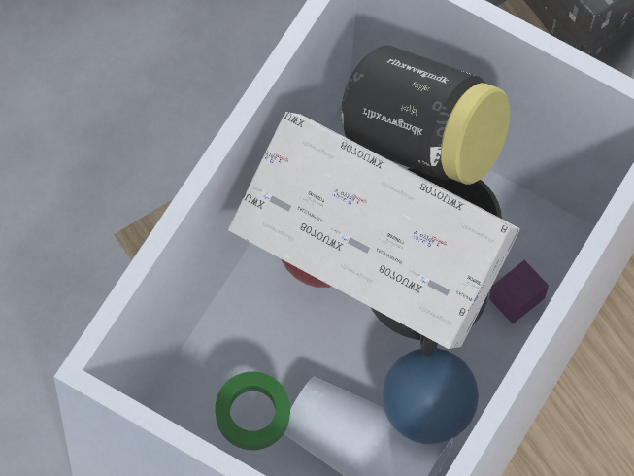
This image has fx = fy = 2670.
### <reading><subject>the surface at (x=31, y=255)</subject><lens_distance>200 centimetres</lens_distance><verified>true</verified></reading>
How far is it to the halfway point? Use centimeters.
Going by the figure you gave, it's 100 centimetres.

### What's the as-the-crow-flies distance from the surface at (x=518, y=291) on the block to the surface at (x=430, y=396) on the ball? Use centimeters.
I get 16 centimetres.

